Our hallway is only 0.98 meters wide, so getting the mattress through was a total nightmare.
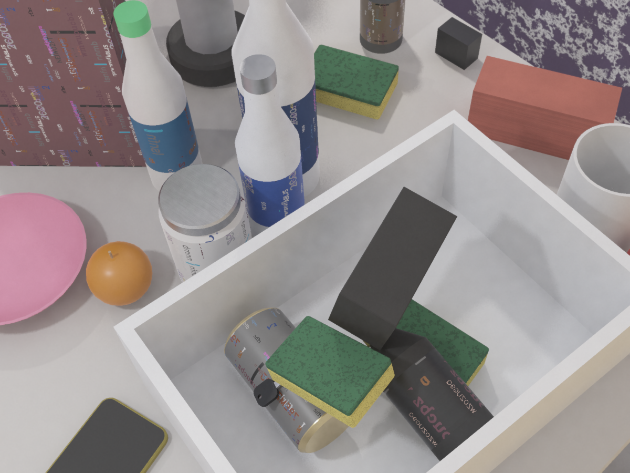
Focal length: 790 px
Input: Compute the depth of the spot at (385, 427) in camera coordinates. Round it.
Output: 0.71 meters
